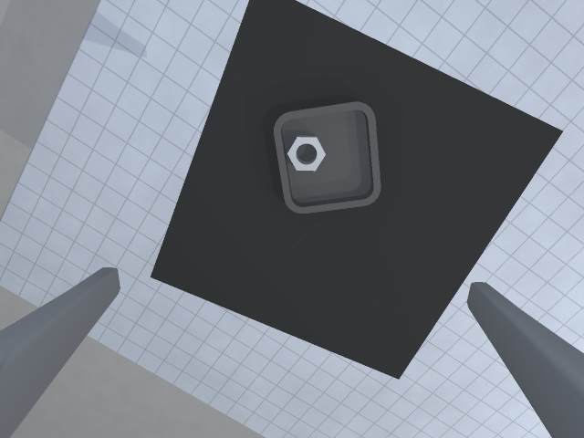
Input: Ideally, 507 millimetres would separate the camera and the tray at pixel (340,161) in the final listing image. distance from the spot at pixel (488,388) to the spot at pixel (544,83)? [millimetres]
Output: Looks like 349 mm.
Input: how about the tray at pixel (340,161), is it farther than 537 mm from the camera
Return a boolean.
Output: false
